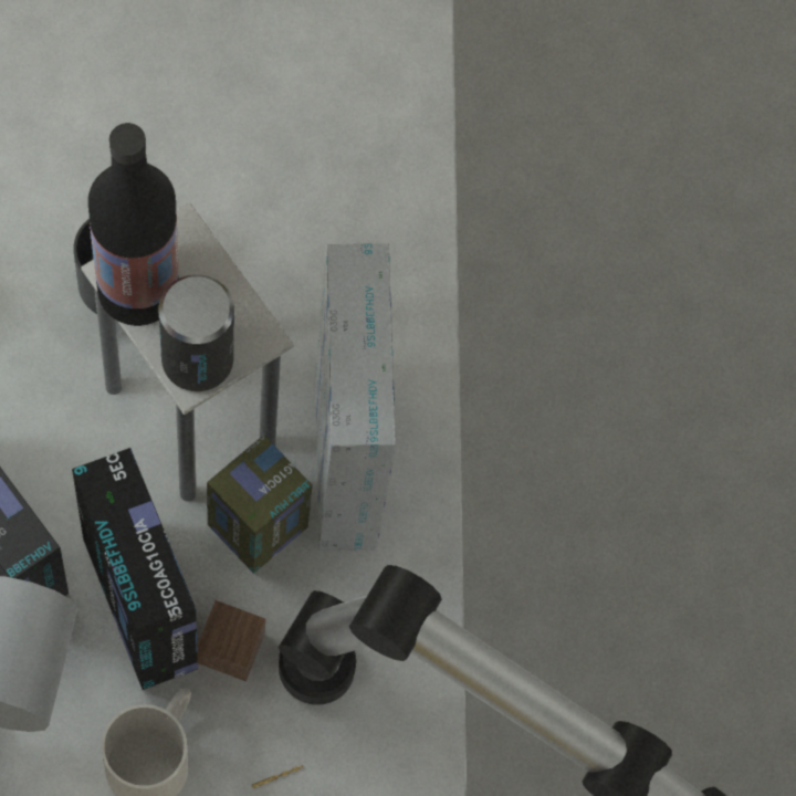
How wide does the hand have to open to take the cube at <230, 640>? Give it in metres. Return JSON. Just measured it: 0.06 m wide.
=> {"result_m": 0.06}
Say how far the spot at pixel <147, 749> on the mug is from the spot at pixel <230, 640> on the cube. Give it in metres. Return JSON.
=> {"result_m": 0.15}
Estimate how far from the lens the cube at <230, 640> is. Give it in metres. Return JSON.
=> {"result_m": 2.67}
